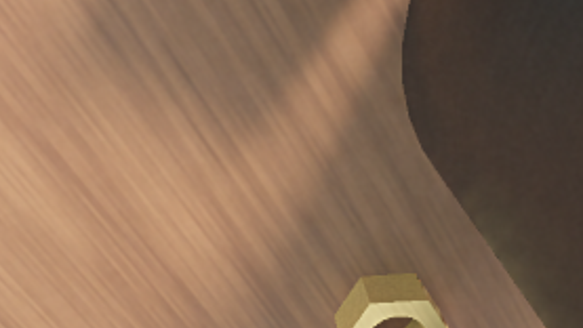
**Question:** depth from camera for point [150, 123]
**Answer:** approximately 4.1 inches

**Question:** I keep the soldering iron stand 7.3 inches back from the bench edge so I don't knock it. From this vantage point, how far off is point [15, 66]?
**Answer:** approximately 3.9 inches

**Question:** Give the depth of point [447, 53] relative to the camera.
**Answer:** approximately 3.3 inches

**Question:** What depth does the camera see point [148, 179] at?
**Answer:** approximately 4.2 inches

